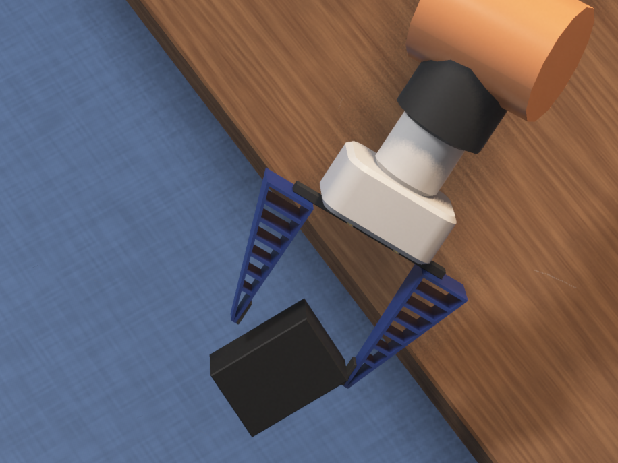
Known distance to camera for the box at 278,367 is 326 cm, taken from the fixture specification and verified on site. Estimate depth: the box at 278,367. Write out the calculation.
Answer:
Depth ≈ 326.0 cm (given)
So the depth is 326.0 cm.
